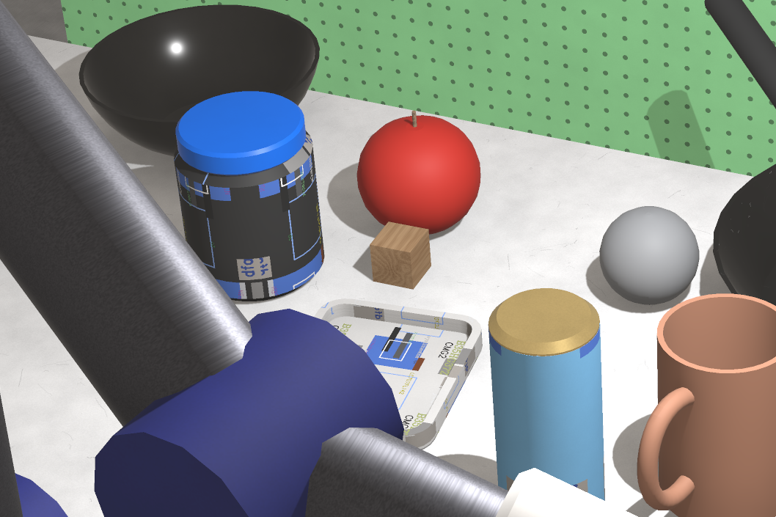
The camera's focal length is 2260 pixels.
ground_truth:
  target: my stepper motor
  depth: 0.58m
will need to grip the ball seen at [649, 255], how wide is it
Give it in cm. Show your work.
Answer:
Distance ~ 128.5 cm
Endpoints: (599, 255), (698, 255)
Apparent size = 698 - 599 = 99 px
Real size = distance * apparent size / focal length = 128.5 * 99 / 2260 = 5.6 cm
